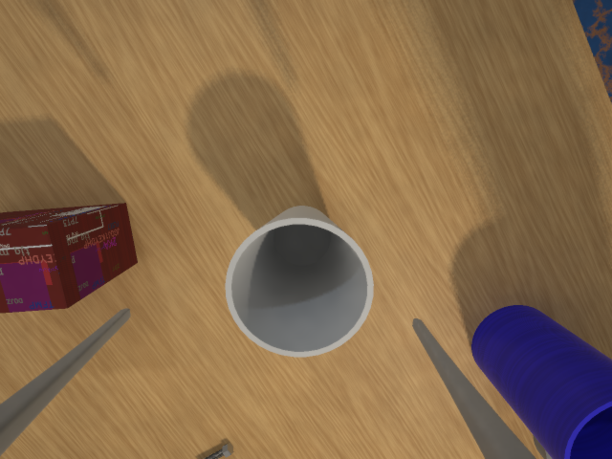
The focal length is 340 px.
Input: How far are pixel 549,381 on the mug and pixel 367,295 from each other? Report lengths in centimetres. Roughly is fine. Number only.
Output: 14
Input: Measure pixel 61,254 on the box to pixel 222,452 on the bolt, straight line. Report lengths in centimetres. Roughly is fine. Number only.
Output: 23
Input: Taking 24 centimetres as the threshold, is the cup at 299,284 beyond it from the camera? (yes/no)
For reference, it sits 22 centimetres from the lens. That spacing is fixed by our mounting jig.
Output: No.
